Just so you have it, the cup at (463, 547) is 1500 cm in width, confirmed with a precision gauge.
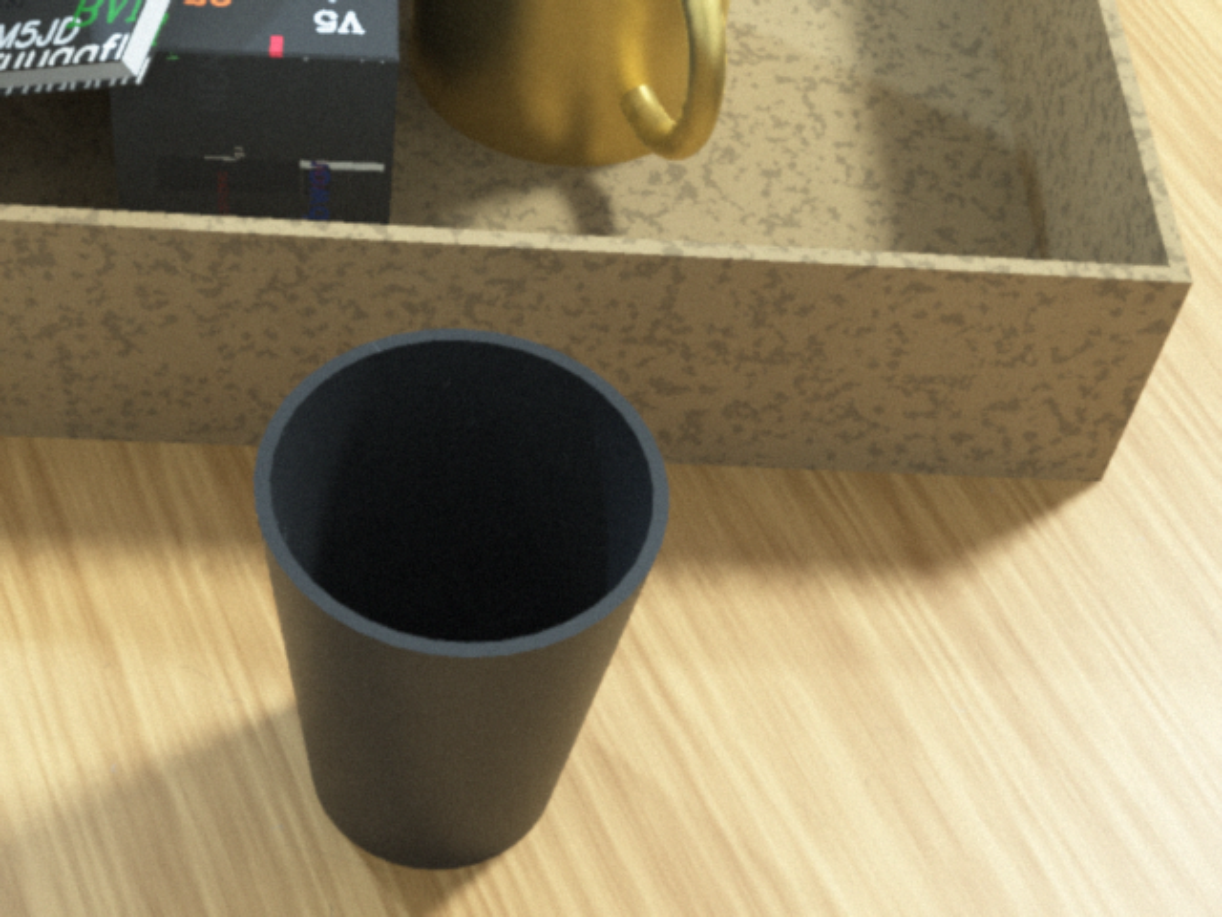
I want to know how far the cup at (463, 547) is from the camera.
48.9 cm
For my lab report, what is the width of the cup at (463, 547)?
Roughly 7.4 cm. The 1500 cm figure must have the wrong number or unit.
